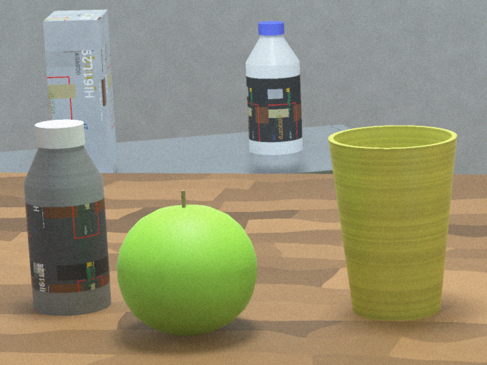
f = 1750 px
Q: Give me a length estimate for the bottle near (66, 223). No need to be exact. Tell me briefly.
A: The true length of the bottle near (66, 223), not its pixel size, is 0.12 m.
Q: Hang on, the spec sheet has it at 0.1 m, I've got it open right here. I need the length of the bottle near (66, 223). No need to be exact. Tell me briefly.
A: The longest visible dimension of the bottle near (66, 223) is 0.1 m.
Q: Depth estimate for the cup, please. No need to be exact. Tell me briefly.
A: The distance from the camera to the cup is 0.86 m.
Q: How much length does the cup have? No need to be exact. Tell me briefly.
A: The overall length of the cup works out to 0.1 m.
